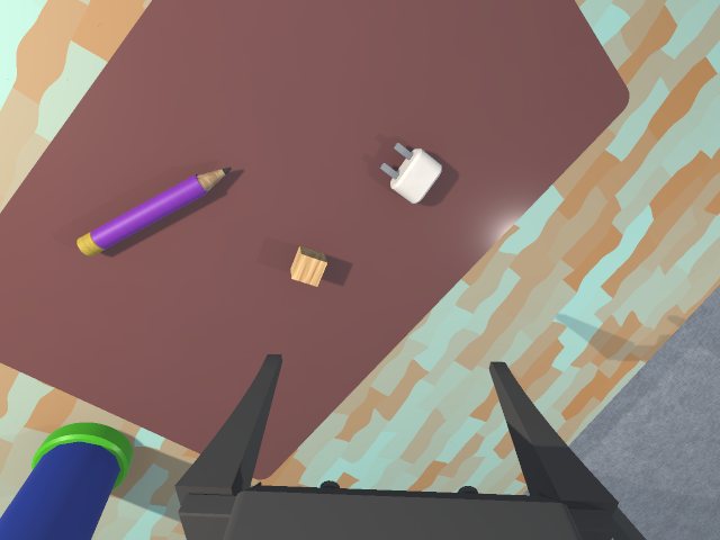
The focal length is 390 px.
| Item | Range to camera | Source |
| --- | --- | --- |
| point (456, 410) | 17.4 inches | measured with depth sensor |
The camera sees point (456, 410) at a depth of 17.4 inches.
